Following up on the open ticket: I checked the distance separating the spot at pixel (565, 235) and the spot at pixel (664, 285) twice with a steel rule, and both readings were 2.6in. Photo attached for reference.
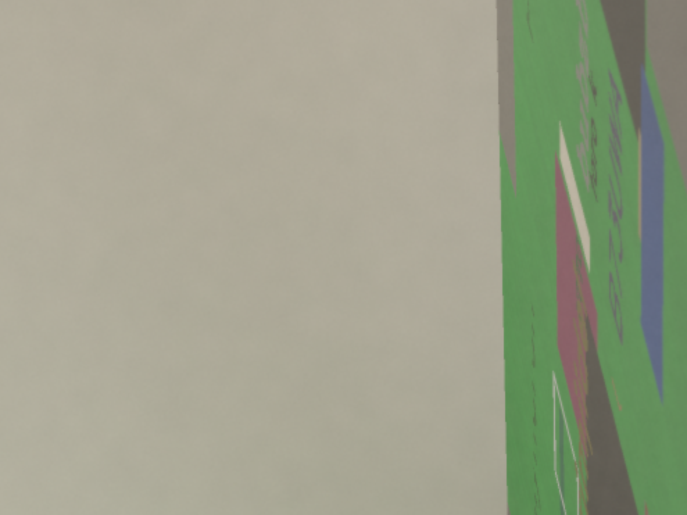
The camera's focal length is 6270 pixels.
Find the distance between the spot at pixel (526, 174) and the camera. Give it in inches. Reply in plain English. The camera is 24.9in from the spot at pixel (526, 174).
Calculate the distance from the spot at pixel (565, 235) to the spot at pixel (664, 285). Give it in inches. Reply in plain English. 2.6in, as you mentioned.
